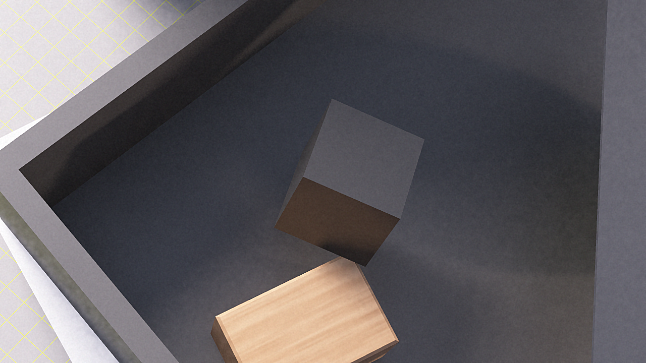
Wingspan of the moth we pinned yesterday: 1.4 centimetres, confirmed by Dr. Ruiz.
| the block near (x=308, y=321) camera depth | 49.4 centimetres |
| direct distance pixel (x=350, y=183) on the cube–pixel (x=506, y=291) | 11.1 centimetres |
